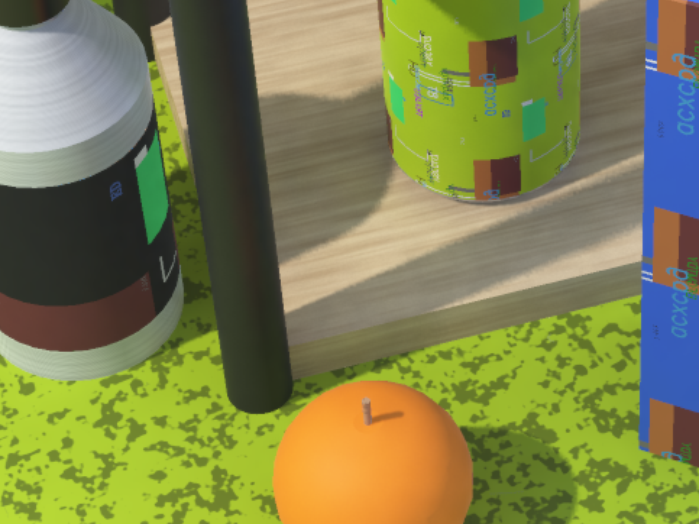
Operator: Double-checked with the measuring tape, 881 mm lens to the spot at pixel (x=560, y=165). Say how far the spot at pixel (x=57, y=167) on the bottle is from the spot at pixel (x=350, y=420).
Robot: 106 mm.
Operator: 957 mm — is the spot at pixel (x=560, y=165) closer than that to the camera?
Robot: Yep.
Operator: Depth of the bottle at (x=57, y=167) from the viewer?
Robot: 799 mm.
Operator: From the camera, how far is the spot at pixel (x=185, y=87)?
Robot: 759 mm.
